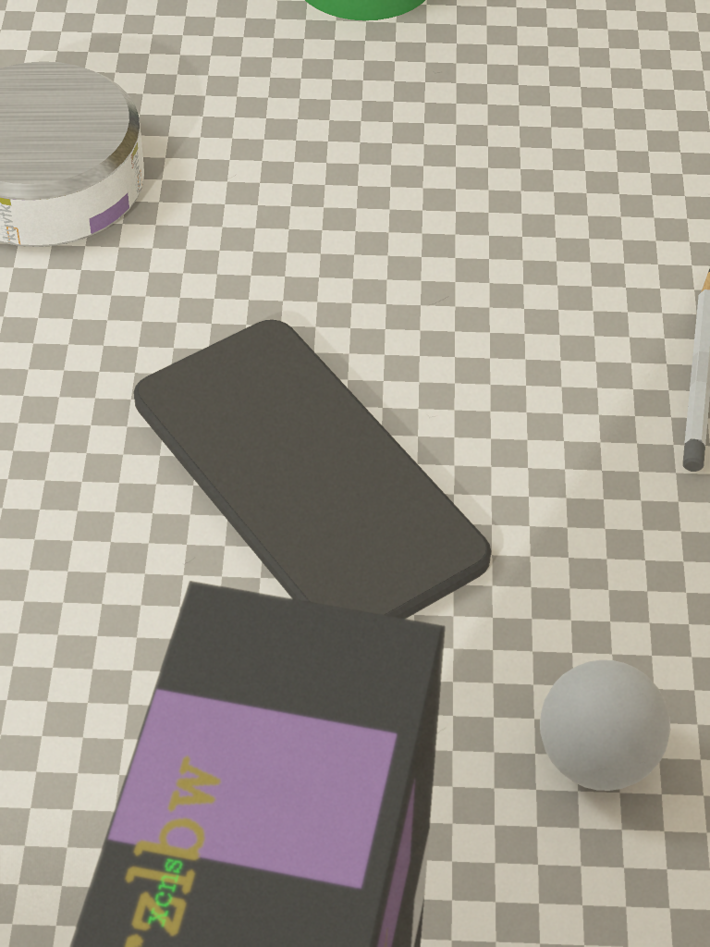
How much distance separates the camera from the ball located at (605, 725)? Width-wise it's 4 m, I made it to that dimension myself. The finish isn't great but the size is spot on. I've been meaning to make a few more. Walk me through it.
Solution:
4 m can't be right, so I'll go by the picture.
True span: about 4.2 cm
Edges: (559, 679), (651, 771)
Apparent span = sqrt((651 - 559)^2 + (771 - 679)^2) = 130 px
Focal length: about 2010 px
Distance = focal length * true span / apparent span = 2010 * 4.2 / 130 = 64.9 cm
